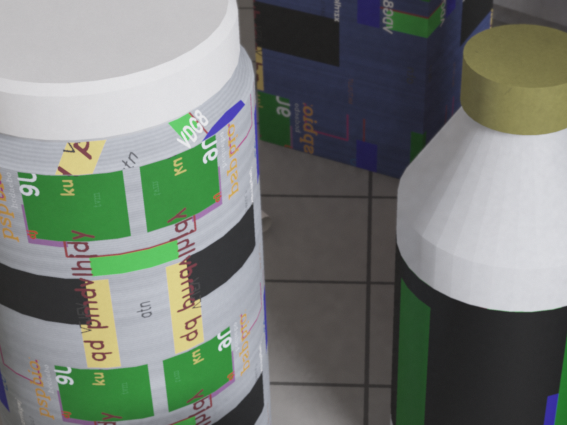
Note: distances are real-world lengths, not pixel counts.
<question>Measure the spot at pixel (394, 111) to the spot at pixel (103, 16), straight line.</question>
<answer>204 mm</answer>
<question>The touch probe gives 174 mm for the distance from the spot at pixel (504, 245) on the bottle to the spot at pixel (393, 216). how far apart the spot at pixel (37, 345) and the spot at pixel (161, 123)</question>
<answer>70 mm</answer>
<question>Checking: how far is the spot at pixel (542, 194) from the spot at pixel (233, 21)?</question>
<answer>83 mm</answer>
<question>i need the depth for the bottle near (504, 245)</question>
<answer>300 mm</answer>
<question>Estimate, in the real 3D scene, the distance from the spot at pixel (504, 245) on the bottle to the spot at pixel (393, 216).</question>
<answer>174 mm</answer>
